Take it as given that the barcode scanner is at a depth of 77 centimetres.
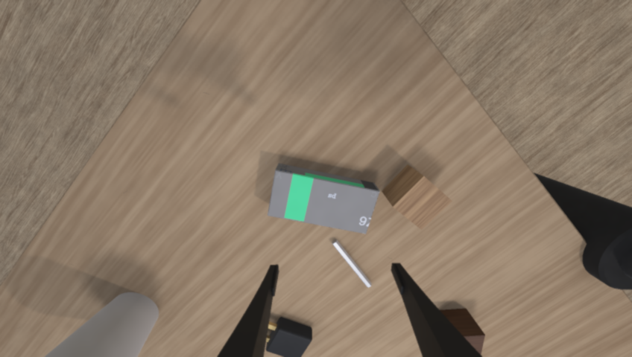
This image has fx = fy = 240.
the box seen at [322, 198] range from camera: 23 centimetres
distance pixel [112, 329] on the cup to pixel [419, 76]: 38.5 centimetres
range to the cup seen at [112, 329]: 24.5 centimetres
